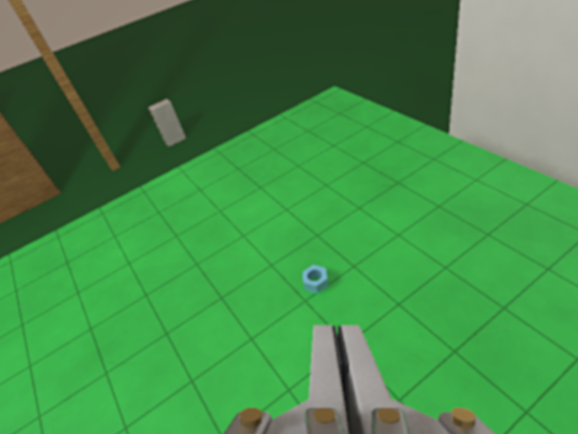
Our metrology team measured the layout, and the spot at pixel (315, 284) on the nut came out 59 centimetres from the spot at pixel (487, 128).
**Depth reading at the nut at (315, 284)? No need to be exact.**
It's 33 centimetres away.

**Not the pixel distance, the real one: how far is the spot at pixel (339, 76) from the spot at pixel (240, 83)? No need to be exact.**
I get 63 centimetres.

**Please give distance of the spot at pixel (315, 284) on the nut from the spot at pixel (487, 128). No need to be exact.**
It comes to 59 centimetres.

